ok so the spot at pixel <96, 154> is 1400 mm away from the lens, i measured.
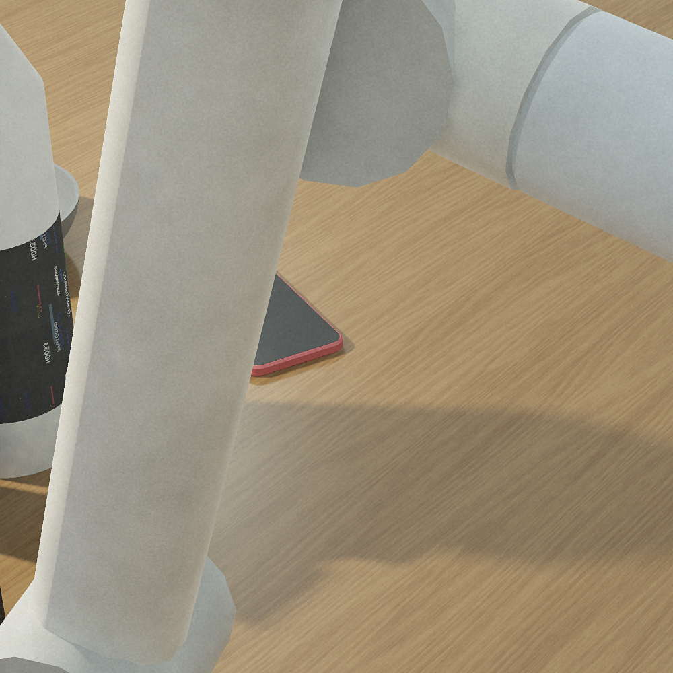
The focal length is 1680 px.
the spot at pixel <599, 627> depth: 909 mm
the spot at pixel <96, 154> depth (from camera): 1400 mm
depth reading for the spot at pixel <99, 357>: 548 mm
